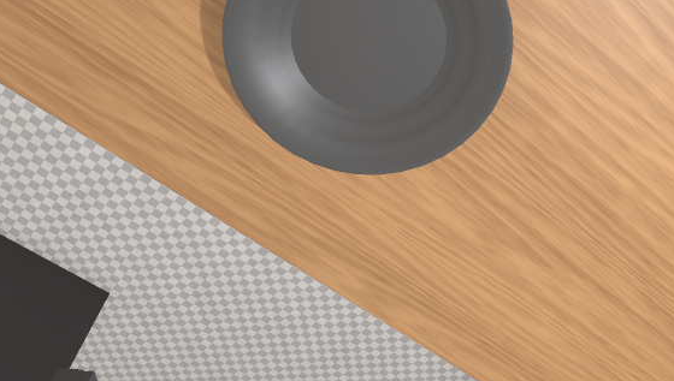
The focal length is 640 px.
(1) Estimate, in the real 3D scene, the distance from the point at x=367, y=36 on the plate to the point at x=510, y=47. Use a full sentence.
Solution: A straight line from the point at x=367, y=36 on the plate to the point at x=510, y=47 would be 73 millimetres long.
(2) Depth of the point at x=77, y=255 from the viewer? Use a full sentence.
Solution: The distance between the lens and the point at x=77, y=255 is 1681 millimetres.
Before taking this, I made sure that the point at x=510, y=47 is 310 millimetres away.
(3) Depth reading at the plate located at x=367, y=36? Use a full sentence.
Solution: In camera coordinates, the plate located at x=367, y=36 has a depth of 329 millimetres.
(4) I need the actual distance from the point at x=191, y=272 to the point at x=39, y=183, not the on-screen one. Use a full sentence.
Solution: As the crow flies, the point at x=191, y=272 to the point at x=39, y=183 is 415 millimetres.
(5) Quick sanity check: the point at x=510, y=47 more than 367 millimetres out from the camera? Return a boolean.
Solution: False
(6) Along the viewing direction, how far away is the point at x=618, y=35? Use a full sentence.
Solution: The range from the camera to the point at x=618, y=35 is 321 millimetres.
